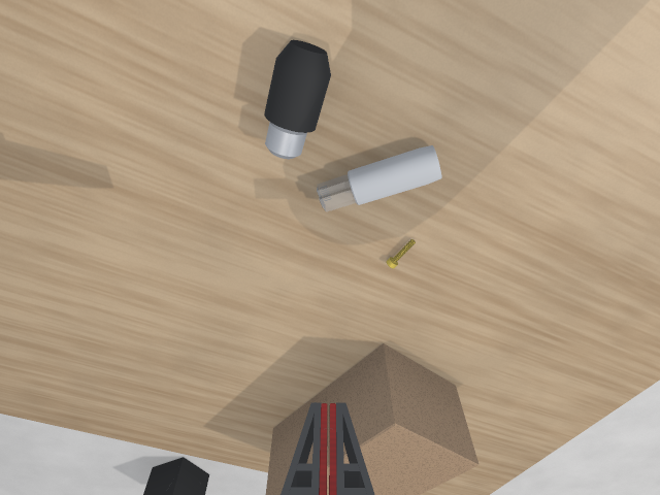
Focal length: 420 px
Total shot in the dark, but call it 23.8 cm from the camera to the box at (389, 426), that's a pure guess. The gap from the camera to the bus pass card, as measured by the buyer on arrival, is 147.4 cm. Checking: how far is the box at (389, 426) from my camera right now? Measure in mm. Approximately 214 millimetres.
